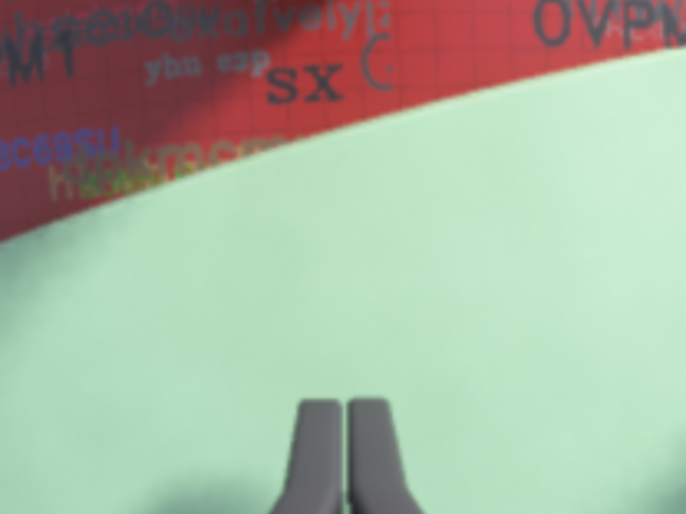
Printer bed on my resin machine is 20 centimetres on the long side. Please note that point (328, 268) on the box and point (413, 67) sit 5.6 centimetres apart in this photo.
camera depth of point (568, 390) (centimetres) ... 15.8
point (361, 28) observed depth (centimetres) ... 16.7
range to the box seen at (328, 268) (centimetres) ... 15.3
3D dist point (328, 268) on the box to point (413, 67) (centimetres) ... 5.6
